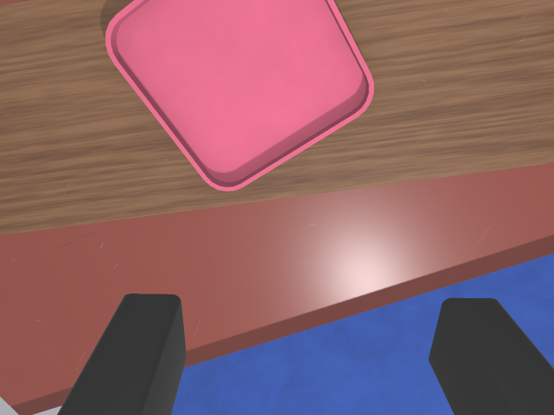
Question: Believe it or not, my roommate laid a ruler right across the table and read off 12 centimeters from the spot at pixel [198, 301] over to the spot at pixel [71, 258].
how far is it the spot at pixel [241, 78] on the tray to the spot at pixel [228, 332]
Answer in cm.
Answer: ~24.4 centimeters

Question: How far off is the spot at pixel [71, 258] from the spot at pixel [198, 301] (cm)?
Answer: 12 centimeters

